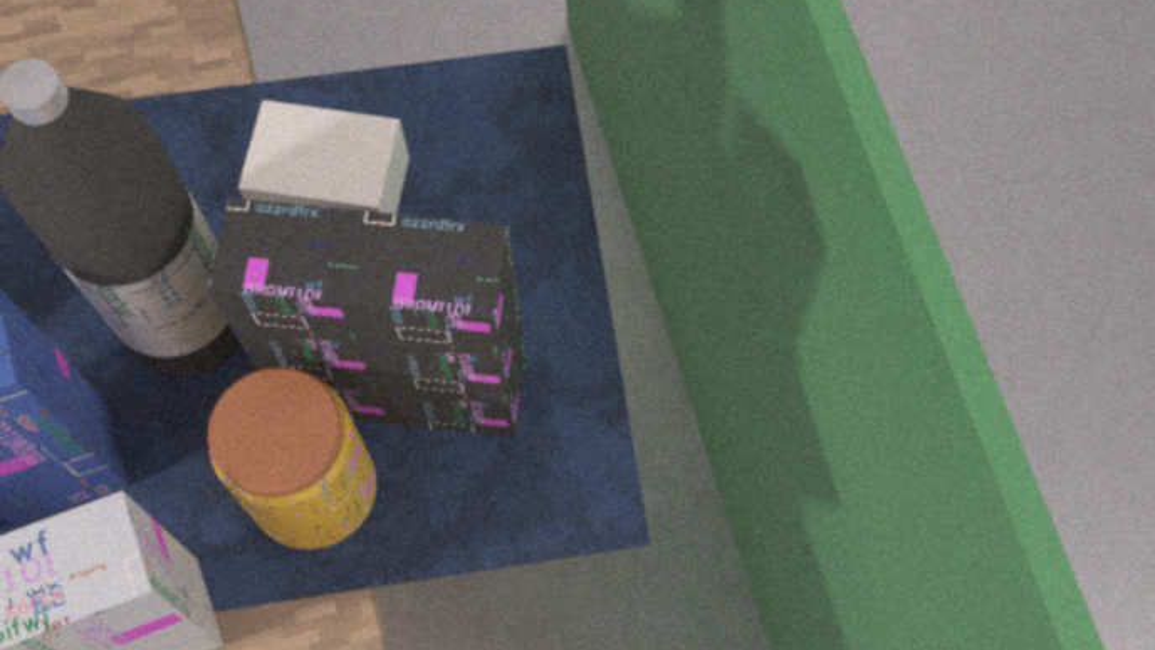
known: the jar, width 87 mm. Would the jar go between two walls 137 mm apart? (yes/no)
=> Yes
